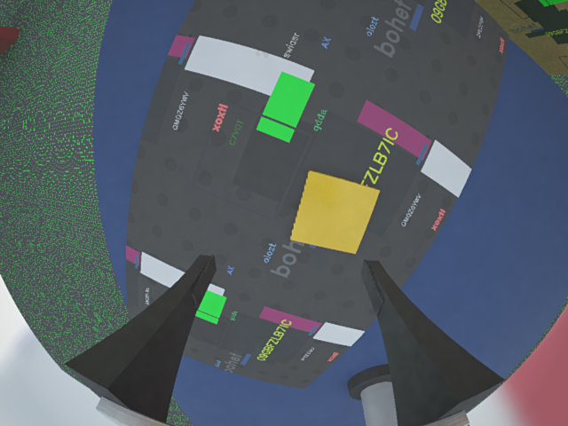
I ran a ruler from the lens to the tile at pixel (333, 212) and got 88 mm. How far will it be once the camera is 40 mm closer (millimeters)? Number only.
48
